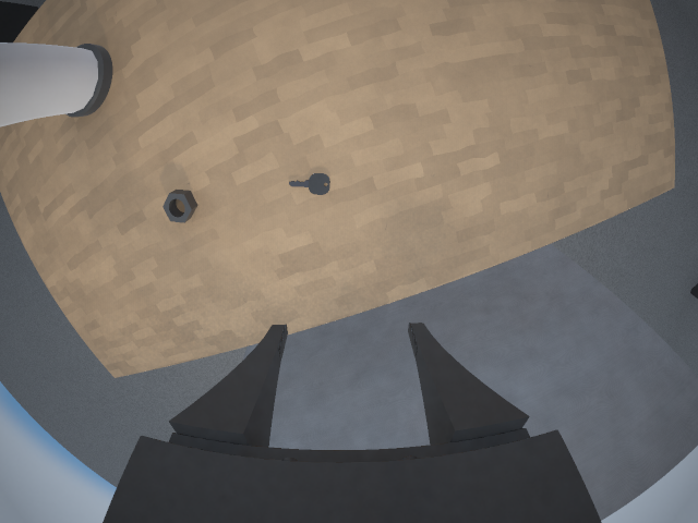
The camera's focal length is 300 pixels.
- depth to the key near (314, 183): 293 millimeters.
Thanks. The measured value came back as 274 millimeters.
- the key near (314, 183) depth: 274 millimeters.
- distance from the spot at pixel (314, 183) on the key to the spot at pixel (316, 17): 158 millimeters.
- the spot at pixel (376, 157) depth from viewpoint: 268 millimeters.
